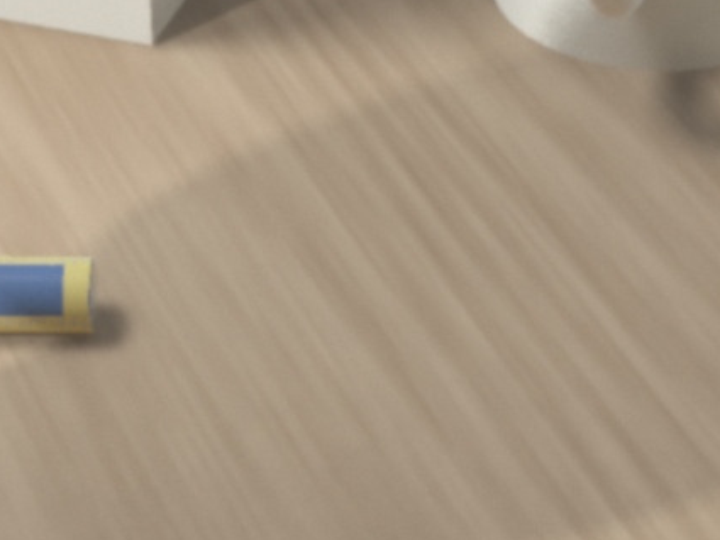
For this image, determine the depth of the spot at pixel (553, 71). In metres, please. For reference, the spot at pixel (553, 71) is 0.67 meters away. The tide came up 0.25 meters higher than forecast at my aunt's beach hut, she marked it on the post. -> 0.67
